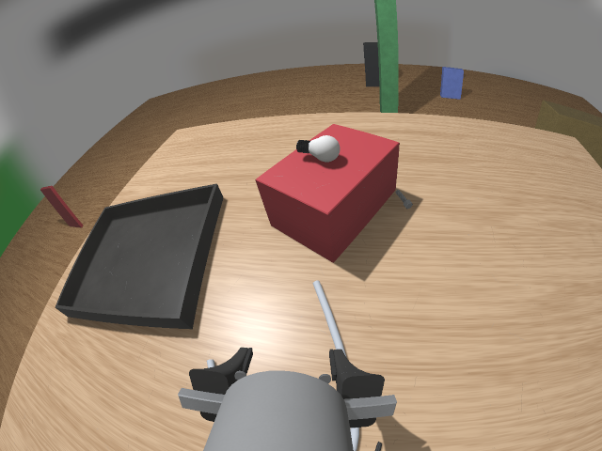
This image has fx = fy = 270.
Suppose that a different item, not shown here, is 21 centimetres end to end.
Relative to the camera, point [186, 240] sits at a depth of 31.9 centimetres.
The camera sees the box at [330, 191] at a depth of 23.4 centimetres.
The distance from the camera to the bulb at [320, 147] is 24.7 centimetres.
